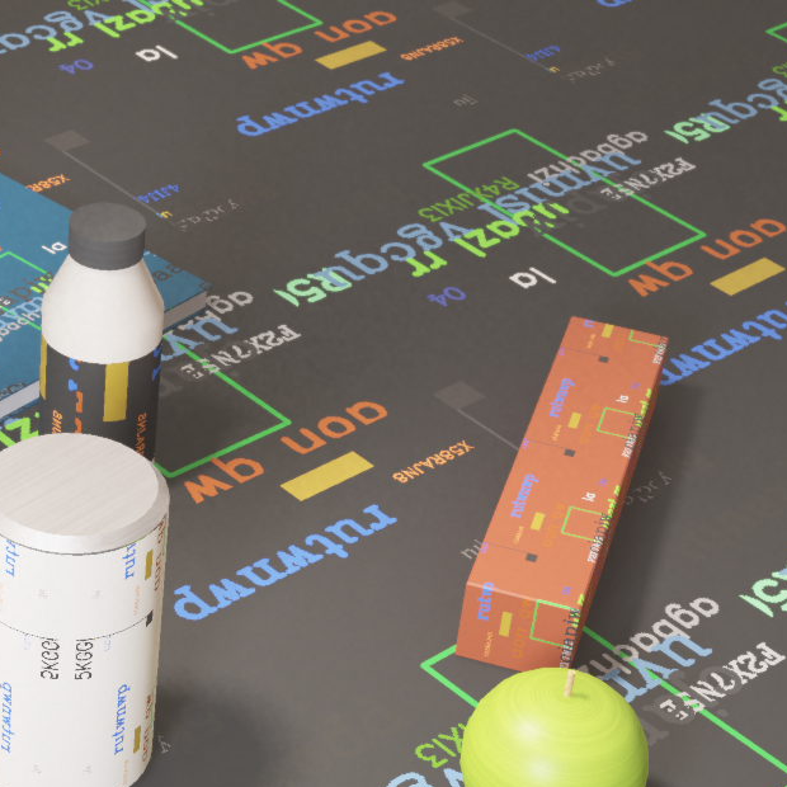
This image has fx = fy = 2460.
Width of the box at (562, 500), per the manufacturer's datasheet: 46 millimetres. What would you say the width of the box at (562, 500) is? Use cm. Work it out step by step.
True size = 4.6 cm (your figure)
No estimate is needed, so the answer is 4.6 cm.
